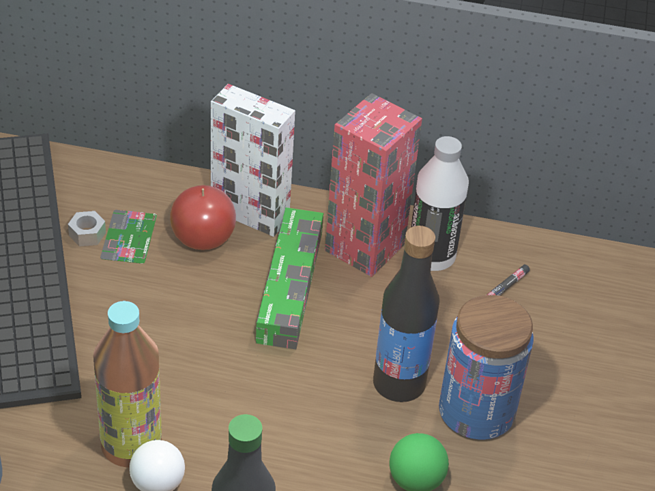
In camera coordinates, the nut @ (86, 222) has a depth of 179 centimeters.
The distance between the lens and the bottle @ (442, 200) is 170 centimeters.
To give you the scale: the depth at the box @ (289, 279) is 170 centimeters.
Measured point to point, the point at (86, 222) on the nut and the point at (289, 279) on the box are 27 centimeters apart.
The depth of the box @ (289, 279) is 170 centimeters.
